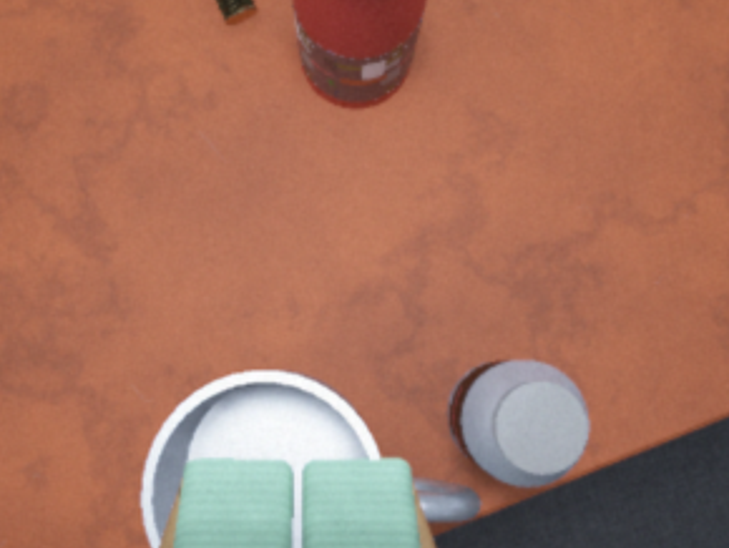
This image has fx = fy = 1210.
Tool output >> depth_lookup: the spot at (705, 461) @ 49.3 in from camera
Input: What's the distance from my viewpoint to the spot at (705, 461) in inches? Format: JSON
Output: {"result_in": 49.3}
